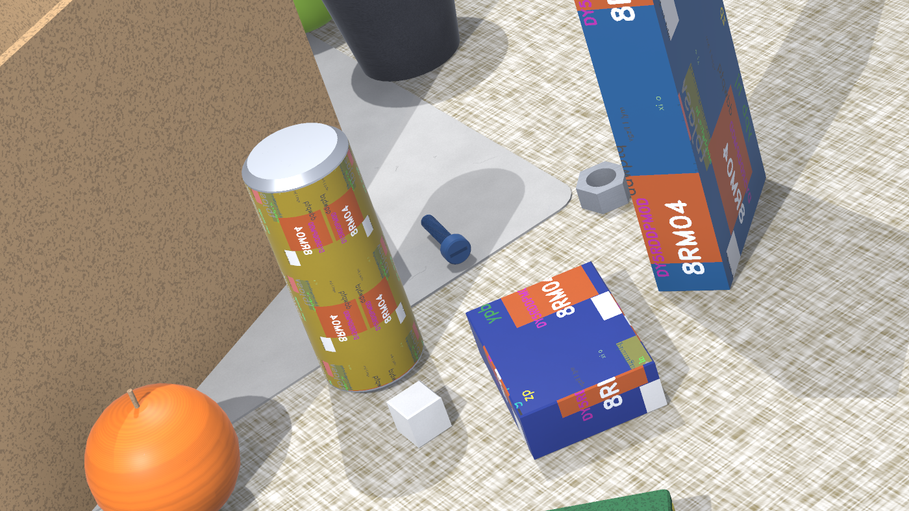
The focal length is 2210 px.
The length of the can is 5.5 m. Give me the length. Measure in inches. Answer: It looks closer to 5.5 inches, so I'd double-check that 5.5 m.
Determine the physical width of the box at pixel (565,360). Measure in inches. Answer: approximately 2.7 inches
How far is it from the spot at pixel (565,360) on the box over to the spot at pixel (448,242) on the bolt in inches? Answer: approximately 5.8 inches
